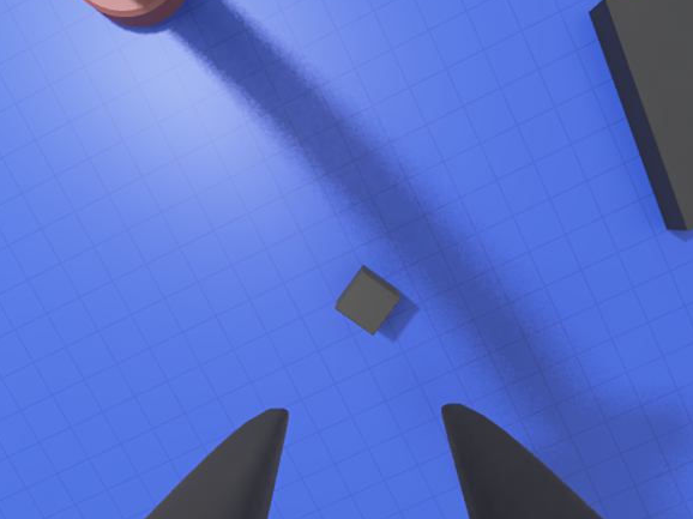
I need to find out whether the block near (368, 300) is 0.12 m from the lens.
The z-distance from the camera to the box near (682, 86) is 0.29 m.
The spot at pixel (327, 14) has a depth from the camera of 0.32 m.
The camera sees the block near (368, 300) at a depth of 0.31 m.
